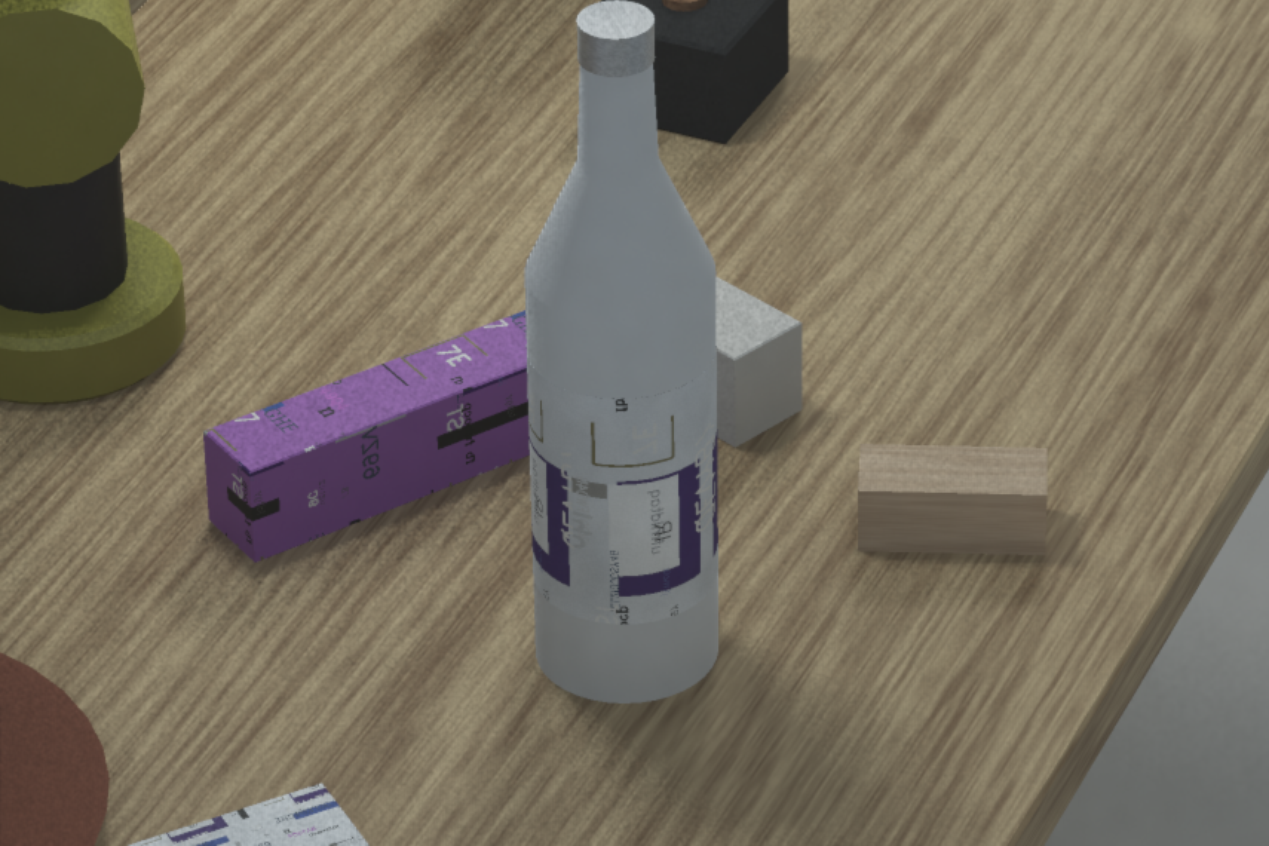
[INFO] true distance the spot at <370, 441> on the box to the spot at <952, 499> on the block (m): 0.25
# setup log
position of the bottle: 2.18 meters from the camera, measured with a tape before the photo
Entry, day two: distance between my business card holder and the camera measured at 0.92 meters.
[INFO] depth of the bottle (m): 2.18
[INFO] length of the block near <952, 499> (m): 0.08
